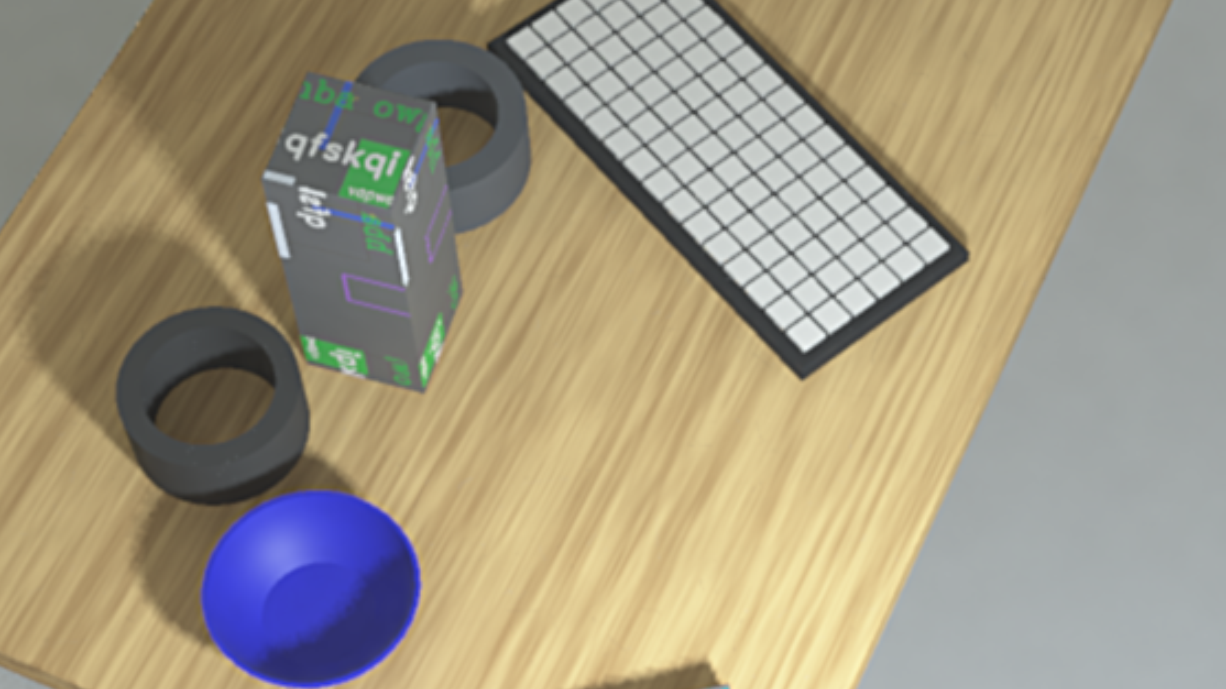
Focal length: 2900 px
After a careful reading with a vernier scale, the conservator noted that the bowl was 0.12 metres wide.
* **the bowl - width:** 0.12 metres
